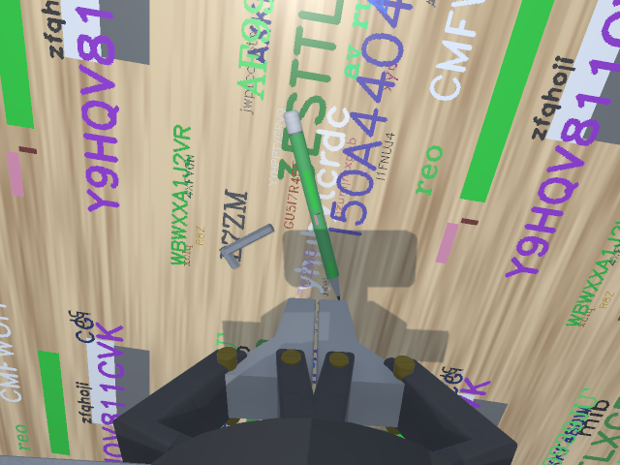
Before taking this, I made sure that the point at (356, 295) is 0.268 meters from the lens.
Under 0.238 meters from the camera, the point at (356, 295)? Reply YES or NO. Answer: NO
